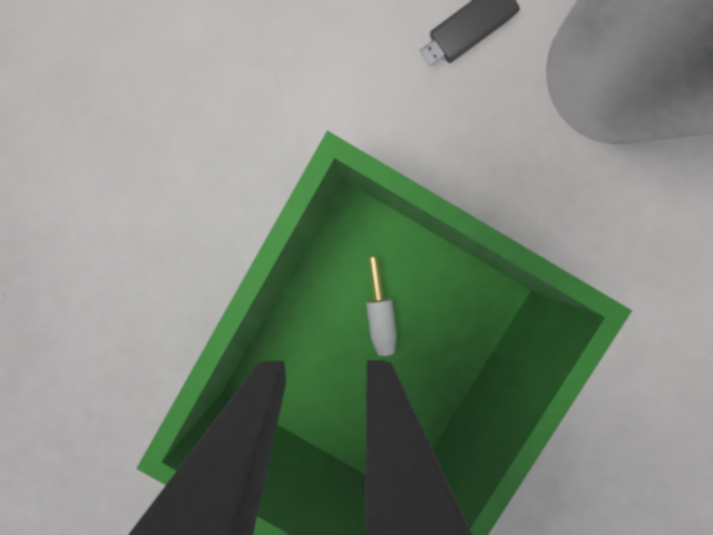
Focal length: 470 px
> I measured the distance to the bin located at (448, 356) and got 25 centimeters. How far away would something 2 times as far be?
50 centimeters
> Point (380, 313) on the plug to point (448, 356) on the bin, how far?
4.7 centimeters
